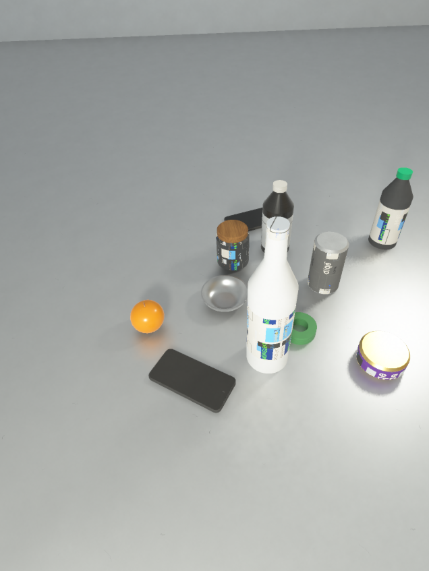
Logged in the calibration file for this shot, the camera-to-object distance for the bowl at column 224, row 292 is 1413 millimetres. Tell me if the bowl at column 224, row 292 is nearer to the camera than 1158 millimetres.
no
